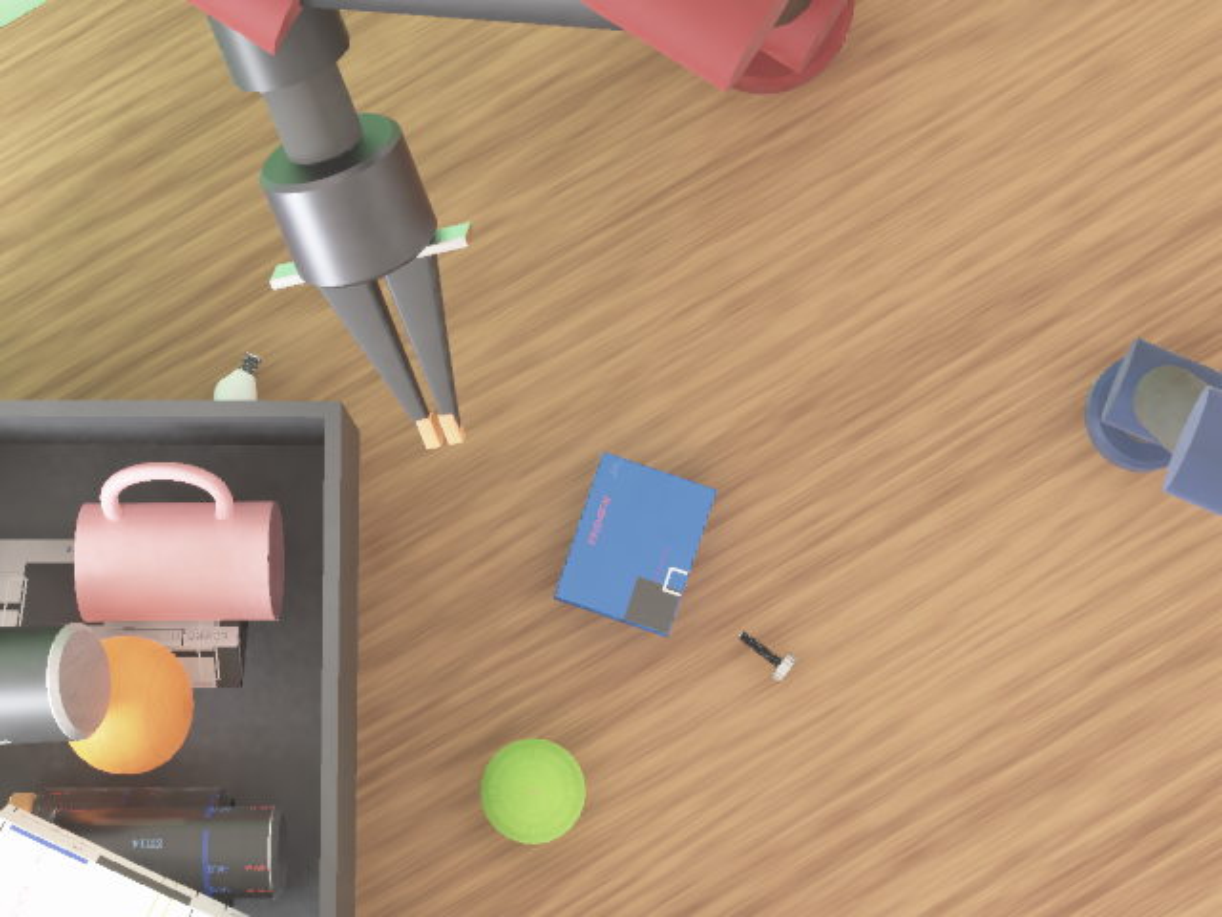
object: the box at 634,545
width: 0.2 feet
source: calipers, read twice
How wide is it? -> 0.2 feet
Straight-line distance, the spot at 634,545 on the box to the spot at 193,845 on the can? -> 0.9 feet
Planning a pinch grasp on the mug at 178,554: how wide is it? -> 0.3 feet
